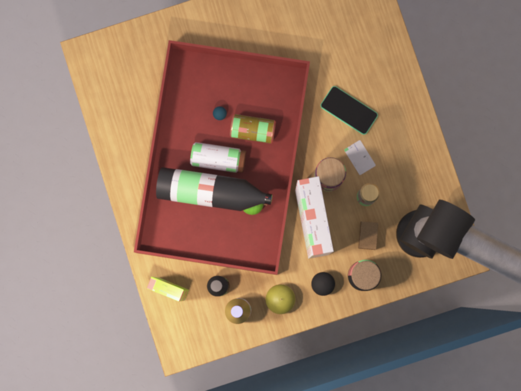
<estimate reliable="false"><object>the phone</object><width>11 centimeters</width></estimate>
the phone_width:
8 centimeters
